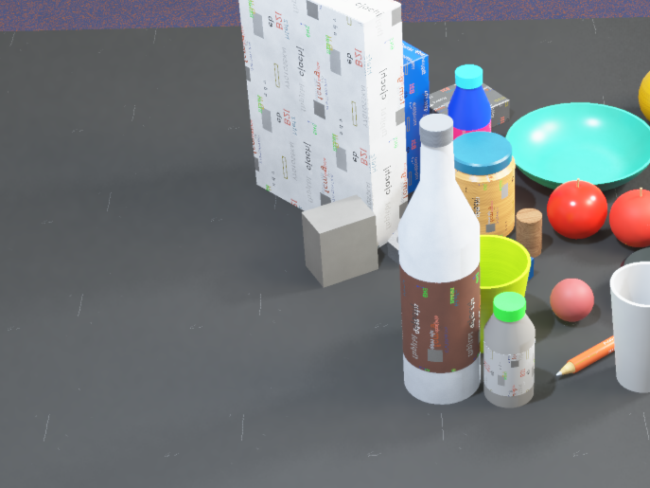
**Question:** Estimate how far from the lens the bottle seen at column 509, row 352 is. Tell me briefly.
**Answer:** The depth is 5.4 ft.

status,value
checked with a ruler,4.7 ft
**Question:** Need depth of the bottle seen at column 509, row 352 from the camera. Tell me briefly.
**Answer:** The depth is 4.7 ft.

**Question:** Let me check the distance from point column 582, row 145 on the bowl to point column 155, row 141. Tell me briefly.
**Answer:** 1.5 ft

